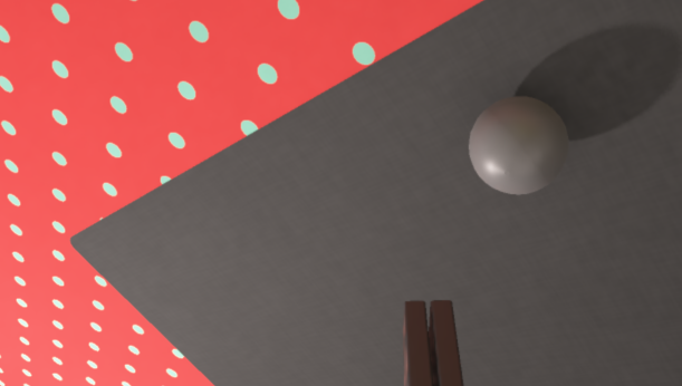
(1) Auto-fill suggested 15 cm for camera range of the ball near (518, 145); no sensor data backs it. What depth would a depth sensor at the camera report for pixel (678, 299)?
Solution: About 23.1 cm
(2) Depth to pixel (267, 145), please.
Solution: About 27.5 cm
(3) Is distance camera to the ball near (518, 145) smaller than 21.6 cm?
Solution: Yep
